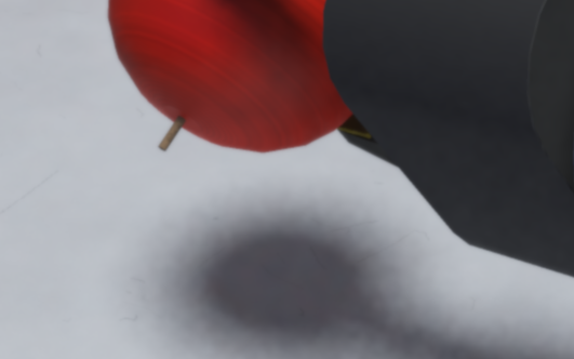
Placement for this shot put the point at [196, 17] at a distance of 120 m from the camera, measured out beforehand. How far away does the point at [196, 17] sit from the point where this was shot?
I think there's been a mix-up: it looks like 0.437 m, not 120 m.

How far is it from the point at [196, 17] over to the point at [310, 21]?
0.029 m.

